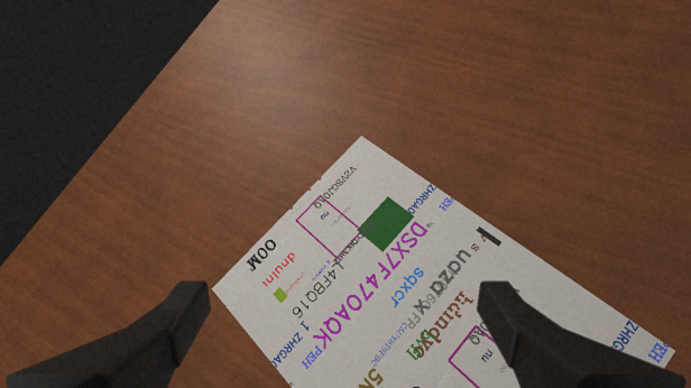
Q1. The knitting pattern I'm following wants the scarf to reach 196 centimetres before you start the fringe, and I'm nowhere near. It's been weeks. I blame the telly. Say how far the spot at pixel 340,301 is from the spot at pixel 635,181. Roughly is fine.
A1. 27 centimetres

